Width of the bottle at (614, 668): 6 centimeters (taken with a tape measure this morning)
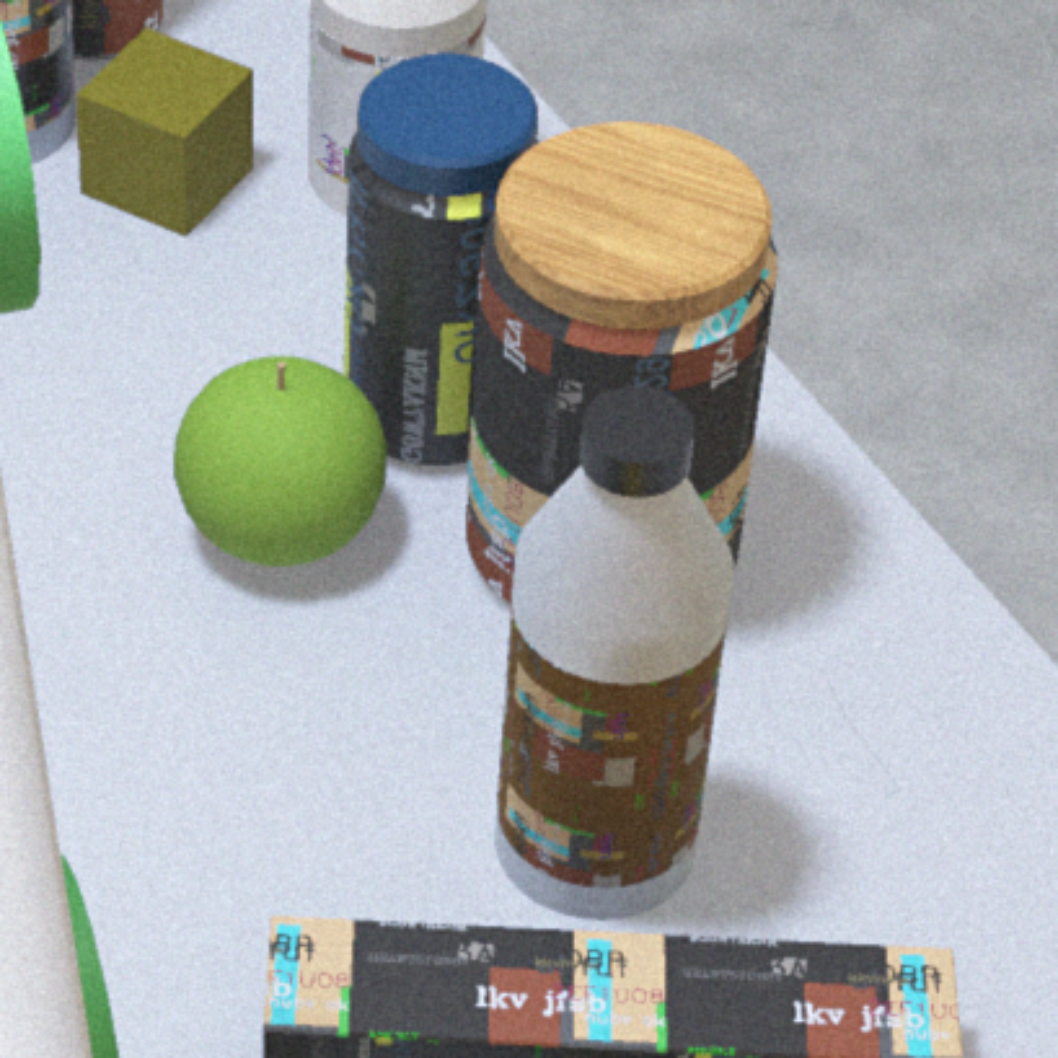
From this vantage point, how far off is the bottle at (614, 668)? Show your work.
Real size = 6.0 cm (given)
Edge pixels: (508, 644), (719, 661)
Apparent size = sqrt((719 - 508)^2 + (661 - 644)^2) = 212 px
Focal length ≈ 3730 px
Distance from the camera = focal length * real size / apparent size = 3730 * 6.0 / 212 = 105.6 cm
